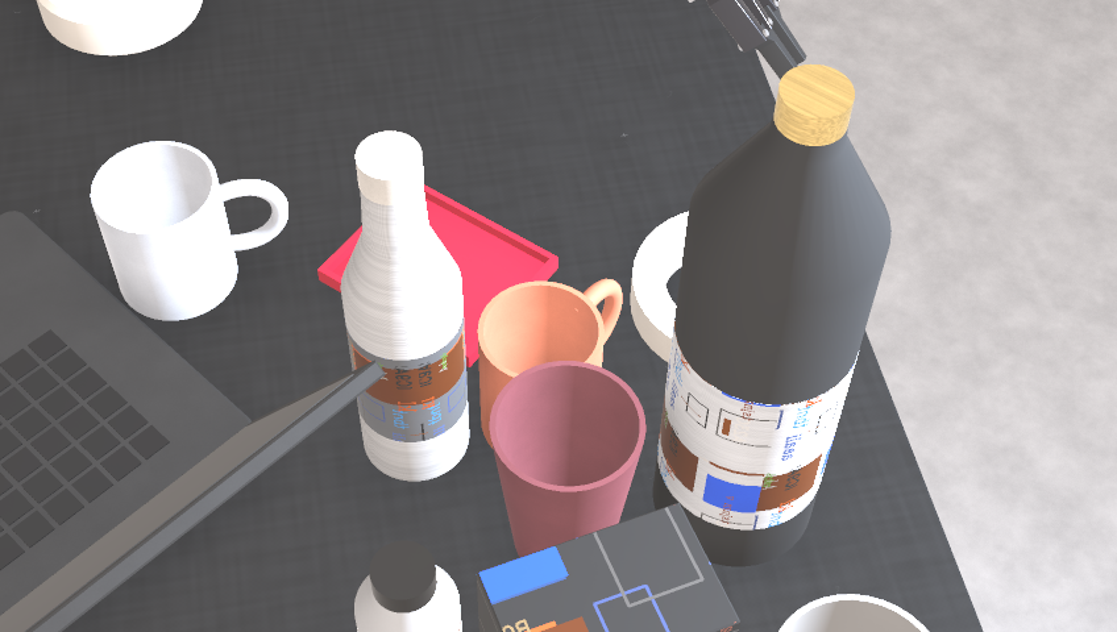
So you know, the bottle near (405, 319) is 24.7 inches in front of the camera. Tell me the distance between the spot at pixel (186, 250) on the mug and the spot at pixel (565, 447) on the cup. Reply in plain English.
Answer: The 3D distance between the spot at pixel (186, 250) on the mug and the spot at pixel (565, 447) on the cup comes to 8.1 inches.
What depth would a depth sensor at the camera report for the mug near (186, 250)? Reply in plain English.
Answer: Along the camera's viewing axis, the mug near (186, 250) is 29.1 inches out.
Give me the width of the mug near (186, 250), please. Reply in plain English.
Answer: The mug near (186, 250) measures 3.3 inches across.
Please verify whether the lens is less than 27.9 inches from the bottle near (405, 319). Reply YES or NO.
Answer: YES
